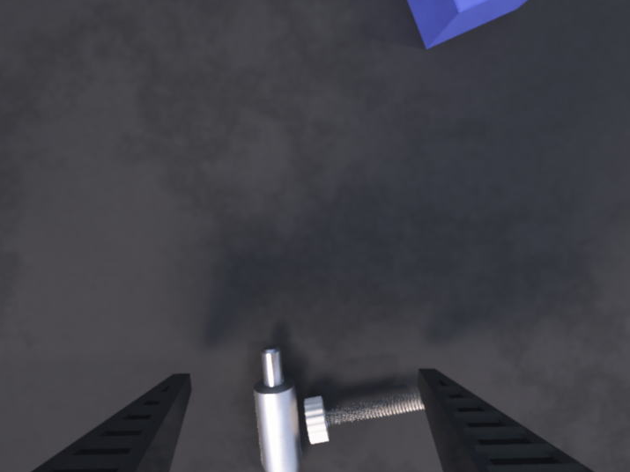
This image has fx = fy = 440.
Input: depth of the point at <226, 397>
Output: 13.2cm
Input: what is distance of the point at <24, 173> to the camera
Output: 12.3cm
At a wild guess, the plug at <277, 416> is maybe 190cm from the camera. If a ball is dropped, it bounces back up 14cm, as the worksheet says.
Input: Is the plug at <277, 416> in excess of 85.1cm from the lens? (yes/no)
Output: No
